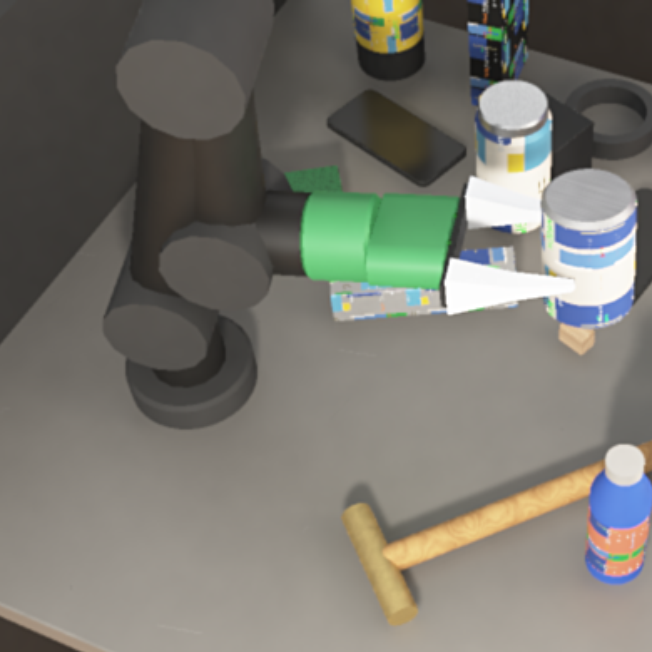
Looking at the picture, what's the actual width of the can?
It's about 0.071 m across.

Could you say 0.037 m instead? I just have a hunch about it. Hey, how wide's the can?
About 0.071 m.

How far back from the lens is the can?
It's about 1.077 m away.

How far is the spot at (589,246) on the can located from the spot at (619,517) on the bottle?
Straight line: 0.214 m.

